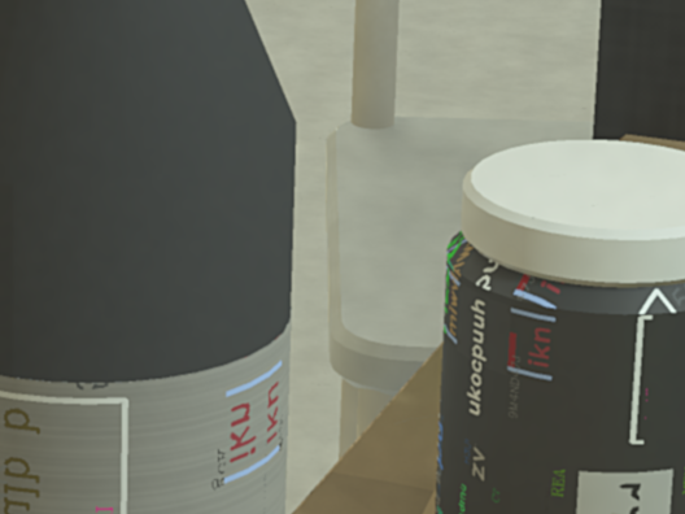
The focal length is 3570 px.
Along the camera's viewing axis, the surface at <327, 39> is 4092 mm out.
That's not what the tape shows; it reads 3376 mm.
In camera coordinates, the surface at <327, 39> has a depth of 3376 mm.
